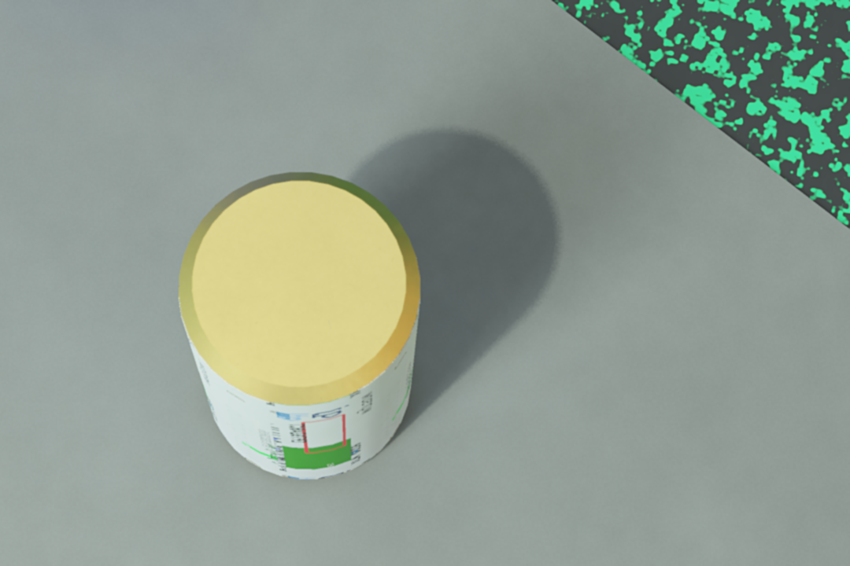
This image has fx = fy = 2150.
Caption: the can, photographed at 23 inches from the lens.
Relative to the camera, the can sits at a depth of 23 inches.
